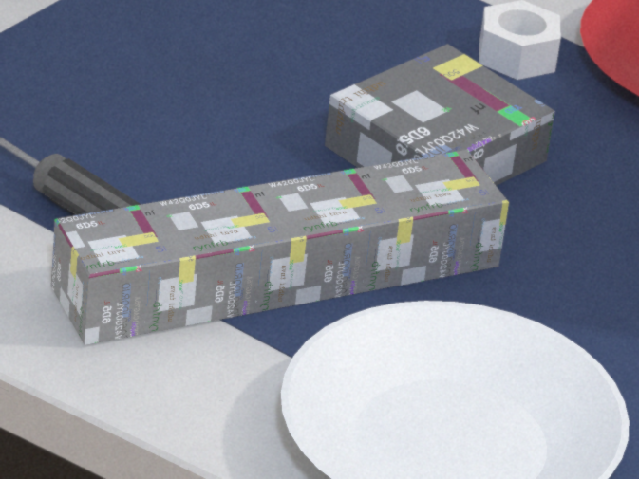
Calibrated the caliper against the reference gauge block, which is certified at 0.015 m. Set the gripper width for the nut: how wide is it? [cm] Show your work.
Distance from the camera ~ 150.0 cm
Edge pixels: (480, 34), (558, 45)
Size in the image = sqrt((558 - 480)**2 + (45 - 34)**2) = 79 px
Focal length ~ 3000 px
Physical size = distance from the camera * size in the image / focal length = 150.0 * 79 / 3000 = 4.0 cm
